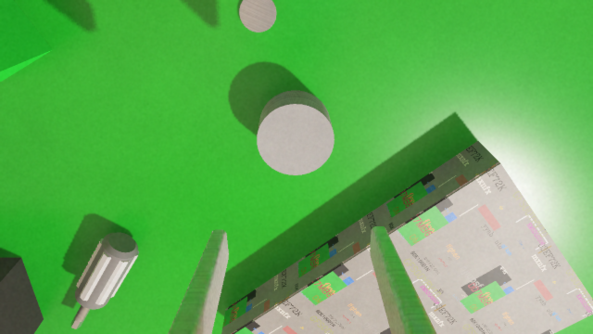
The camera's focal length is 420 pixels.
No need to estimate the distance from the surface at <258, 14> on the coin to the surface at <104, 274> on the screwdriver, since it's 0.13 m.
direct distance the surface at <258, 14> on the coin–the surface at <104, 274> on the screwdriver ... 0.13 m
